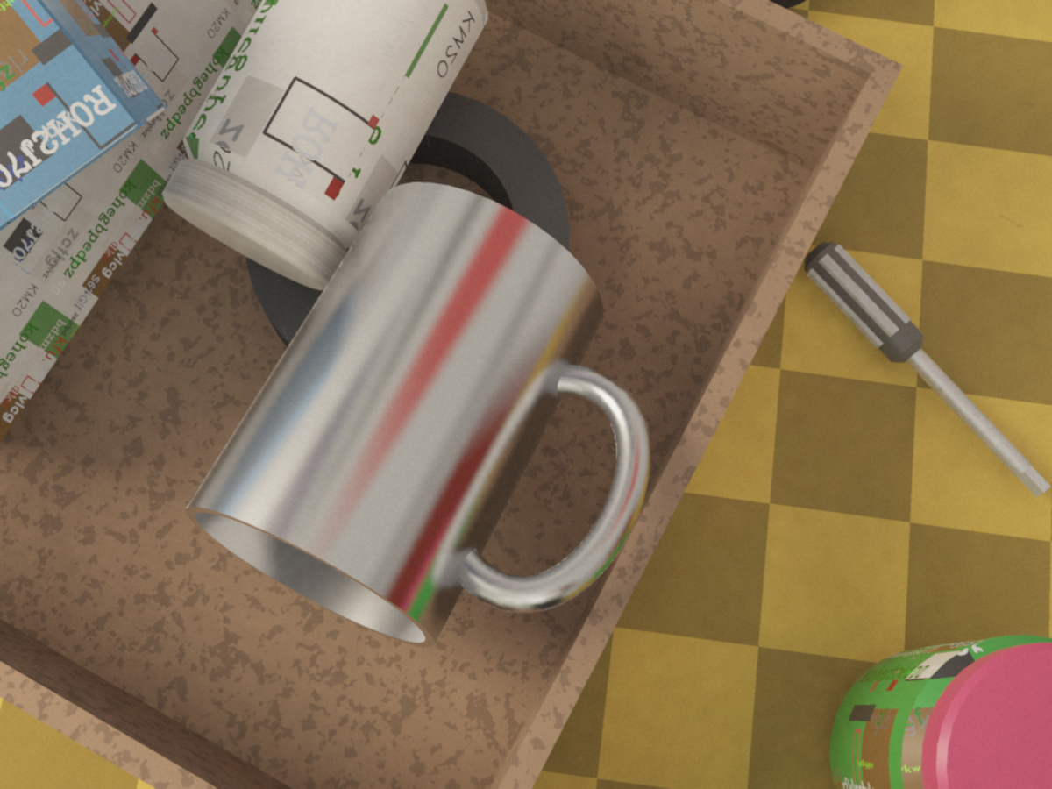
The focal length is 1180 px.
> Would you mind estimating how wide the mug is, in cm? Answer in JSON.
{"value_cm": 10.8}
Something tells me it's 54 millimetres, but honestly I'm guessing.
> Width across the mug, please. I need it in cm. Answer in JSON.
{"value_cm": 10.8}
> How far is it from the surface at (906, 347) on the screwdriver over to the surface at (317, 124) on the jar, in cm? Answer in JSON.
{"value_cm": 21.9}
